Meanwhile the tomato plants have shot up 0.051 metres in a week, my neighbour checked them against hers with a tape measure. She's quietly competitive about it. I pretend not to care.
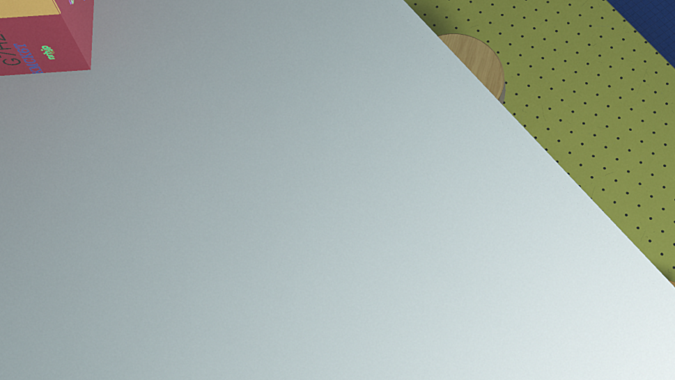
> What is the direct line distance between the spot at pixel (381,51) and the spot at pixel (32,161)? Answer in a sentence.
It comes to 0.113 metres.
